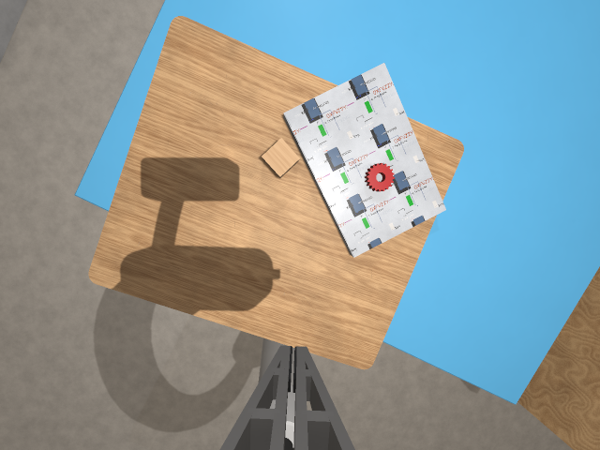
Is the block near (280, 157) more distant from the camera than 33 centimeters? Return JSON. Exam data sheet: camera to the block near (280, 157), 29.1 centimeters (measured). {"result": false}
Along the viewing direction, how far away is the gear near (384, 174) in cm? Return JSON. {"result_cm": 30.5}
